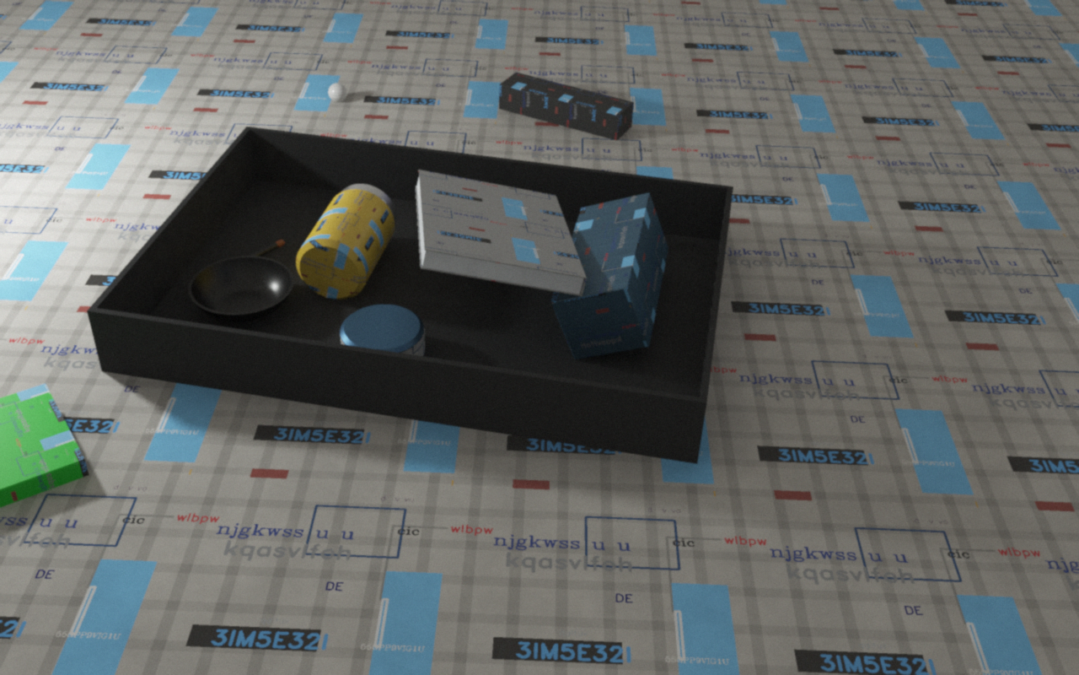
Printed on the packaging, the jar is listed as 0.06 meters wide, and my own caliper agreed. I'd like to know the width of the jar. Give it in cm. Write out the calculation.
Physical span = 6.0 cm (given)
Answer: 6.0 cm
